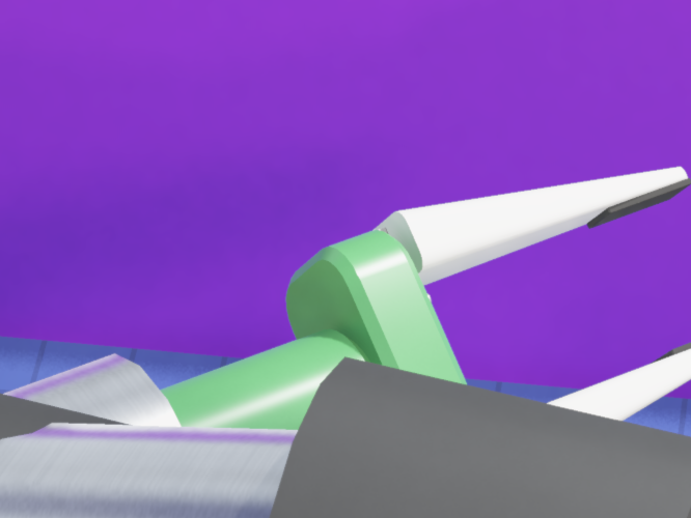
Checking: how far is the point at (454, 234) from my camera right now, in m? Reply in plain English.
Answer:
1.208 m from the camera.
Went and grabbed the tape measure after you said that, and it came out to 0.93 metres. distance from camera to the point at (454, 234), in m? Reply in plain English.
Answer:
Depth: 0.93 m.
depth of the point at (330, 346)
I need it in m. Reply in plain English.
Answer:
Depth: 0.912 m.
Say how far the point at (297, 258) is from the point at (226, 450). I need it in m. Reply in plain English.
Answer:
Straight line: 0.416 m.
